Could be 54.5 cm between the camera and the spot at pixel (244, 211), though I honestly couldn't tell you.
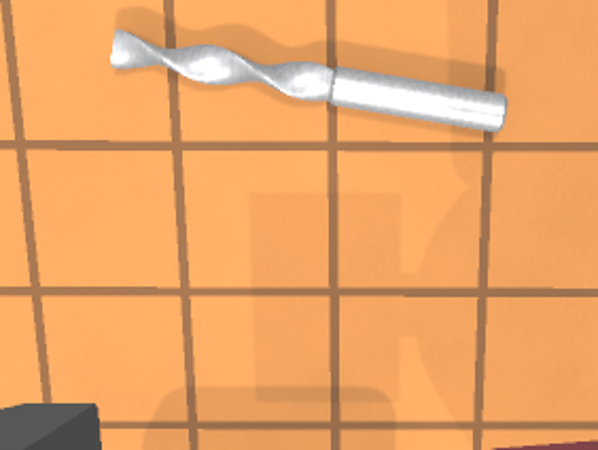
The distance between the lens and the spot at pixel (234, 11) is 23.4 cm.
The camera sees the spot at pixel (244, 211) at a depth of 24.7 cm.
